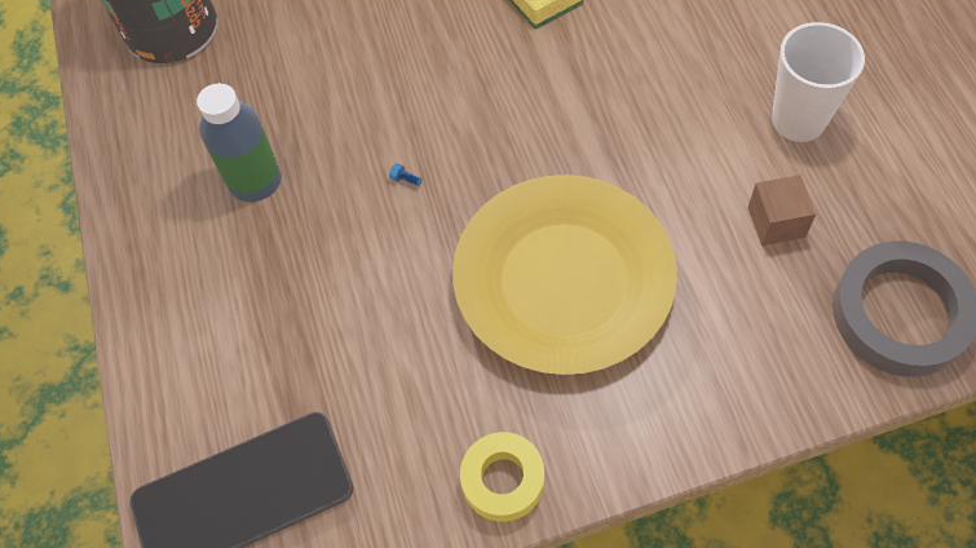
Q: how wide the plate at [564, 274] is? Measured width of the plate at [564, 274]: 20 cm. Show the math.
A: Physical size ≈ 20.0 cm (given)
There's nothing to calculate: the width is 20.0 cm.
